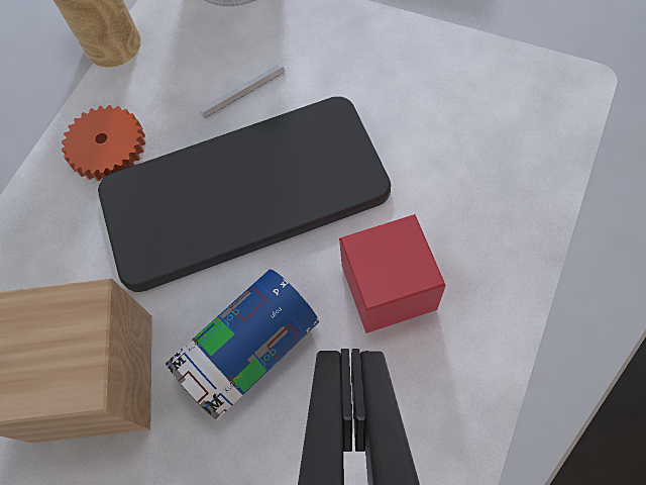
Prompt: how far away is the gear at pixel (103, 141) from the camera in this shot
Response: 33.7 cm

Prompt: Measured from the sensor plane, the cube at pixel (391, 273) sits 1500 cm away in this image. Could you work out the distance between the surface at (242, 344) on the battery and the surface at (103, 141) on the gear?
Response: 15.6 cm

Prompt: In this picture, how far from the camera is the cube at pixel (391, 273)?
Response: About 25.8 cm, going by the photo. Is 1500 cm a typo?

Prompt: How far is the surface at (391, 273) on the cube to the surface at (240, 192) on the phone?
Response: 9.6 cm

